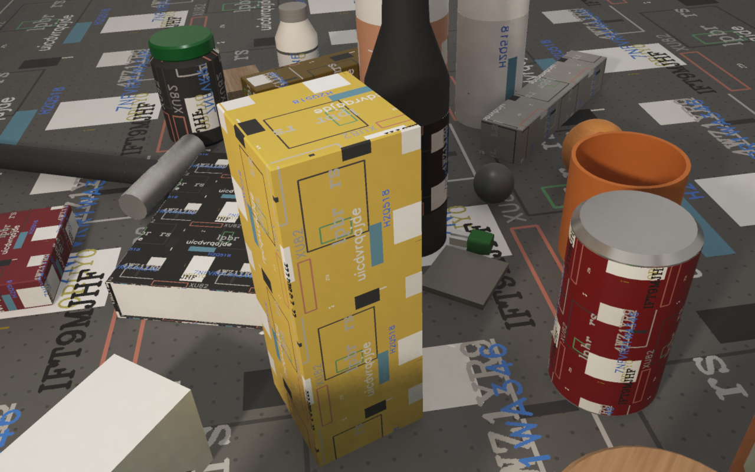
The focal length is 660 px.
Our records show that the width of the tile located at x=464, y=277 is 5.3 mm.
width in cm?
Roughly 5.3 centimeters. The 5.3 mm figure must have the wrong number or unit.
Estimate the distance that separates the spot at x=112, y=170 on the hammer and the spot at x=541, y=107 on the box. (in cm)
41.2 centimeters
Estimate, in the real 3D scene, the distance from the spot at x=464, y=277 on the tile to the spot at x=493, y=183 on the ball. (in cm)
10.2 centimeters
